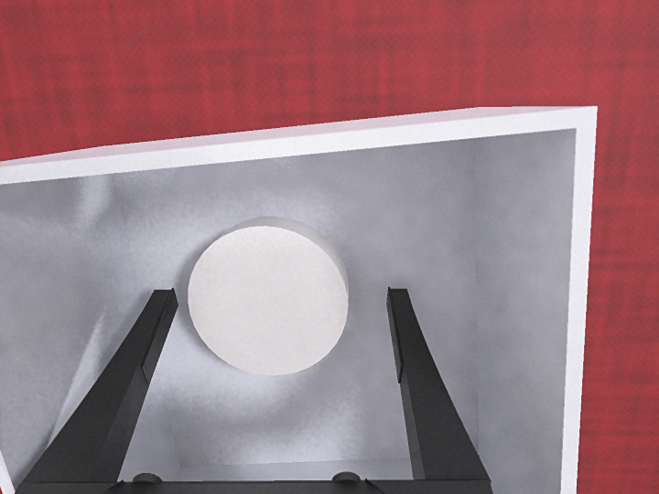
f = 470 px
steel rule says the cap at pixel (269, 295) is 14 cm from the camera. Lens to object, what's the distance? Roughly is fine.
14 cm.
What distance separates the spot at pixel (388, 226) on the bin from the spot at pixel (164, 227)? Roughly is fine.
Approximately 7 cm.
